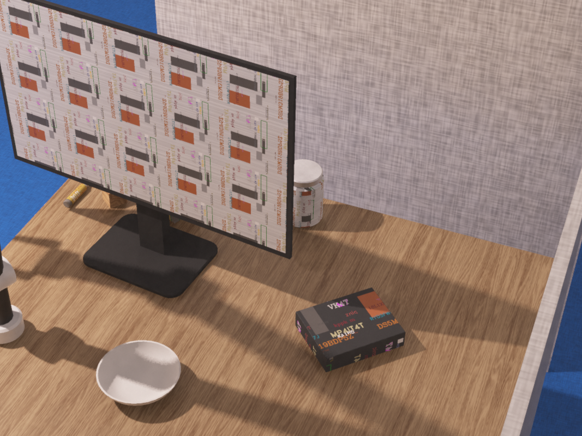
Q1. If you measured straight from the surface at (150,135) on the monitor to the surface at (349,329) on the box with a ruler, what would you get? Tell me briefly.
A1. roughly 0.49 metres

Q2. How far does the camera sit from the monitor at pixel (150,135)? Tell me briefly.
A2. Roughly 1.84 metres.

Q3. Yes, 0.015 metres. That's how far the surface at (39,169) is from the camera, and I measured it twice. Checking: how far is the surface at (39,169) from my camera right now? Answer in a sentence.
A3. Roughly 3.26 metres. The 0.015 metres figure must have the wrong number or unit.

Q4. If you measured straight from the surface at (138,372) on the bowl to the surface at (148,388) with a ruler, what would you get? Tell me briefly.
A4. Somewhere around 0.04 metres.

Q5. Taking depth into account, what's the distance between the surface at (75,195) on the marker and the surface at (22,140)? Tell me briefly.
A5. ~0.19 metres

